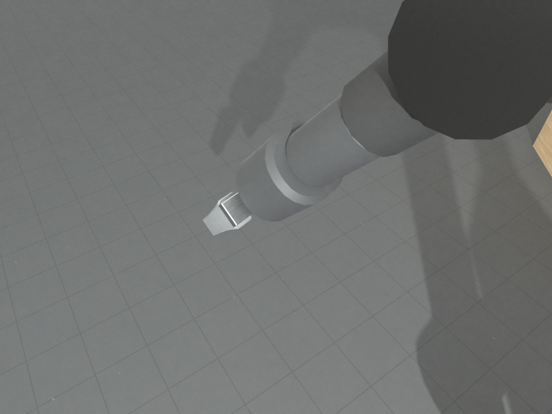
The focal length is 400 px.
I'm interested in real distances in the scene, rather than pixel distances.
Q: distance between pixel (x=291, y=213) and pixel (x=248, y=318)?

Around 23 cm, point to point.

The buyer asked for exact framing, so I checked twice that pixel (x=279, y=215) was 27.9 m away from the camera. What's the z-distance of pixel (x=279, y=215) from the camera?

27.9 m can't be right. It looks like about 27.9 cm.

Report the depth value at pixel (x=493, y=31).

It's 12.8 cm away.

